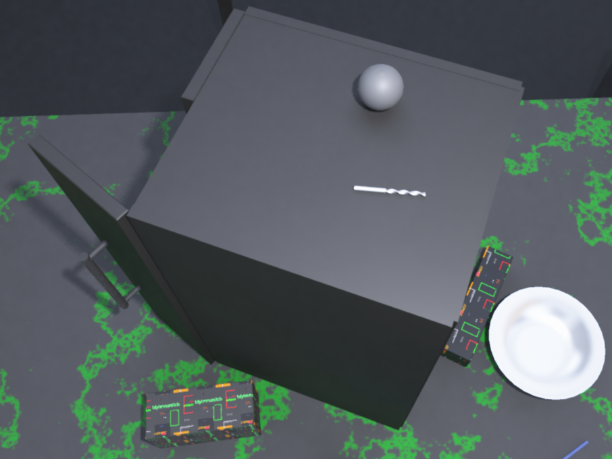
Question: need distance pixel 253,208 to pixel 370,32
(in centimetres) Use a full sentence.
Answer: As the crow flies, pixel 253,208 to pixel 370,32 is 212.2 cm.

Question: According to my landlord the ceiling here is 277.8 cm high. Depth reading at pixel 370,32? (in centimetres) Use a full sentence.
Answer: Measured from the camera, pixel 370,32 is 253 cm away.

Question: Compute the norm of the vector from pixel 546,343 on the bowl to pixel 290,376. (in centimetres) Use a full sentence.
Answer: Pixel 546,343 on the bowl and pixel 290,376 are 41 cm apart.

